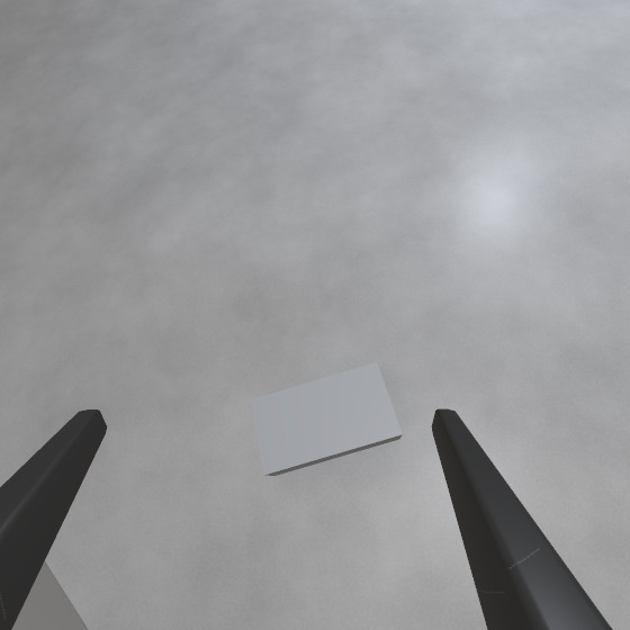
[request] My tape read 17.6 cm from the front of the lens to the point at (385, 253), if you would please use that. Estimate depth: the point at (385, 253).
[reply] 17.6 cm
